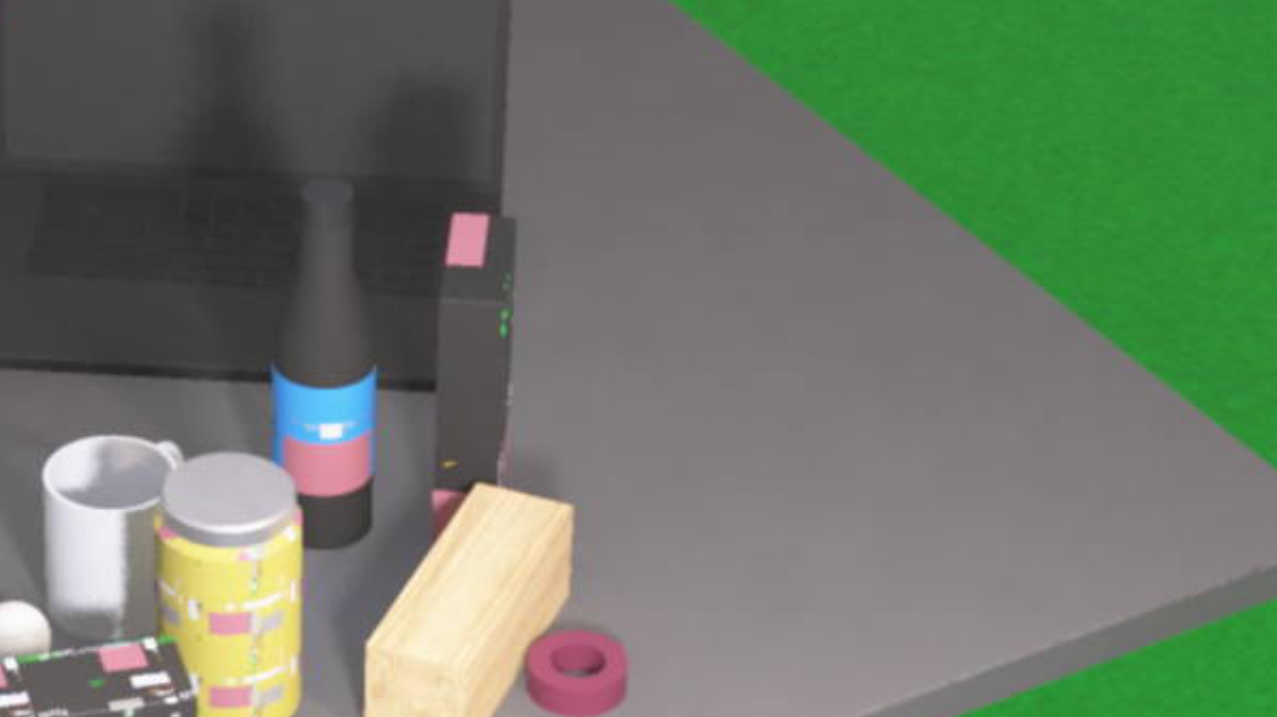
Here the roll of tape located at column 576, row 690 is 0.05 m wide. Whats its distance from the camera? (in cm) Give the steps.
True size = 5.0 cm (as stated)
Edges: (527, 674), (627, 674)
Size in pixels = 627 − 527 = 100 px
Focal length ≈ 4770 px
Distance = focal length × true size ÷ size in pixels = 4770 × 5.0 ÷ 100 = 238.5 cm
